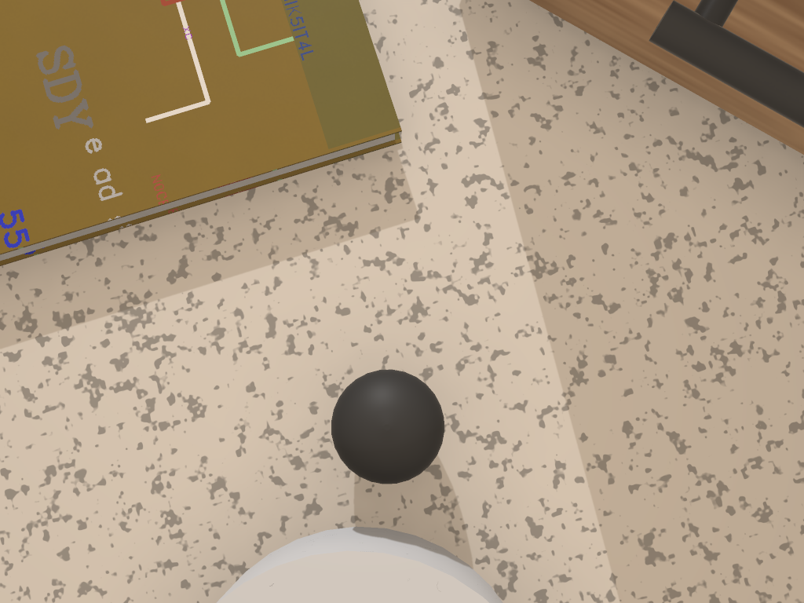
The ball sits 25 cm from the camera.
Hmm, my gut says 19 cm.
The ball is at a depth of 25 cm.
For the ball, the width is 3 cm.
